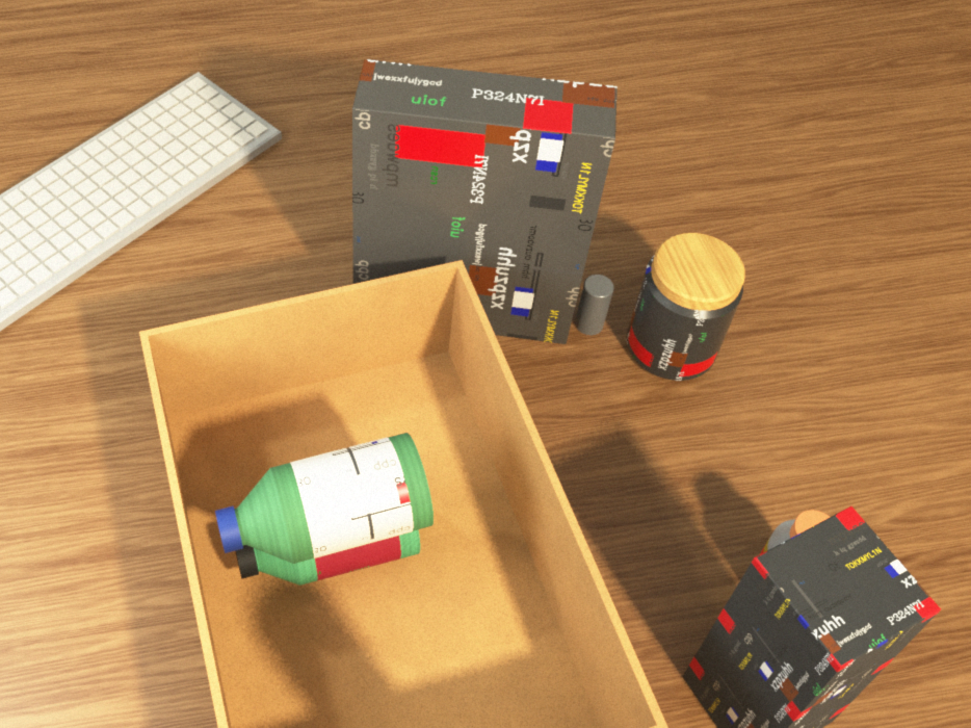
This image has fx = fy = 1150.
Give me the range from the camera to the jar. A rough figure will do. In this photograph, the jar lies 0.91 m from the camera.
0.91 m
